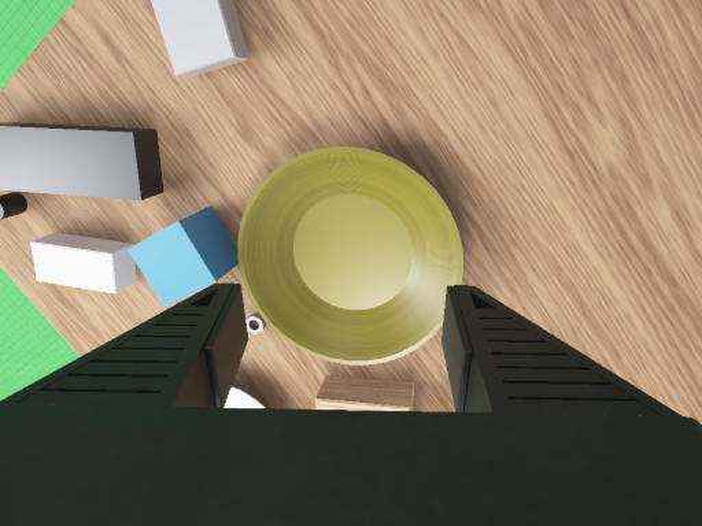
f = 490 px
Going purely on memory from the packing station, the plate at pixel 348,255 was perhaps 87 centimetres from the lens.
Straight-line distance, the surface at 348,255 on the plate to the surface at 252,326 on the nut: 9 centimetres.
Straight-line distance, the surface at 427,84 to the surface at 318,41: 7 centimetres.
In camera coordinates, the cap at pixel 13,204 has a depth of 35 centimetres.
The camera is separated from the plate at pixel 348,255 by 32 centimetres.
